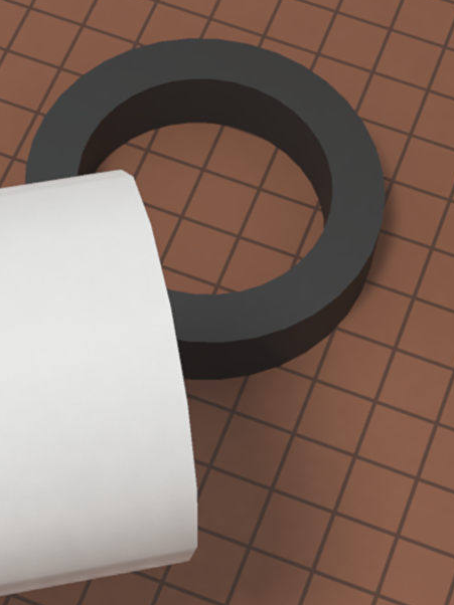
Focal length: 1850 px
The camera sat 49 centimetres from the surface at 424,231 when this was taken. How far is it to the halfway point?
It works out to 24.5 centimetres.
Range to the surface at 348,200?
The depth is 46.9 centimetres.
